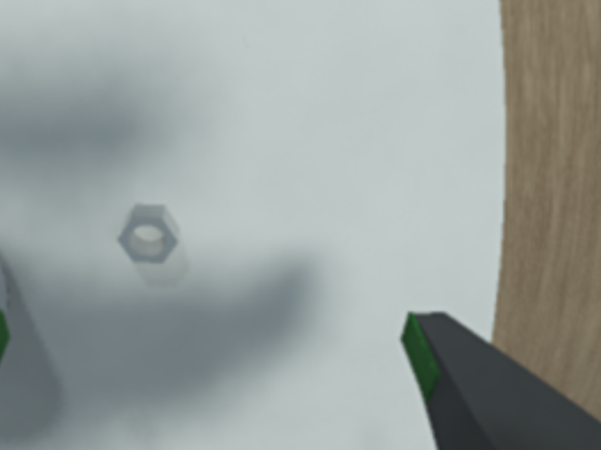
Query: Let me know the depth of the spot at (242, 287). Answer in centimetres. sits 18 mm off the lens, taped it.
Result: I think there's been a mix-up: it looks like 17.7 centimeters, not 18 mm.
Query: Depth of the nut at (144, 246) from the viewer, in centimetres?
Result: About 15.8 centimeters.
